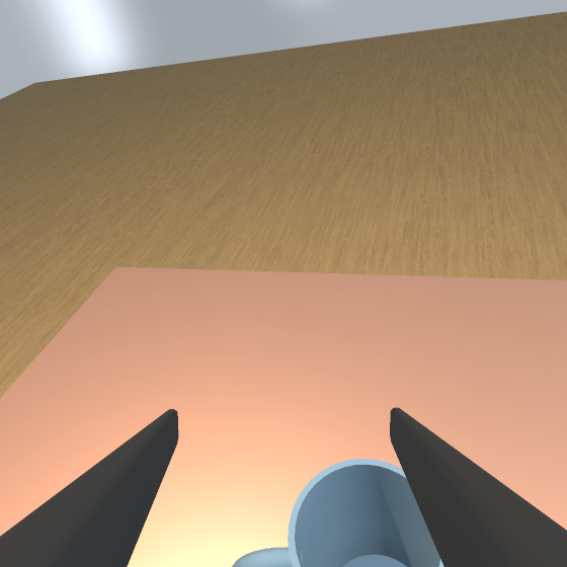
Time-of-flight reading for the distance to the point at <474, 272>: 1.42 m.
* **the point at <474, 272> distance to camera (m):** 1.42
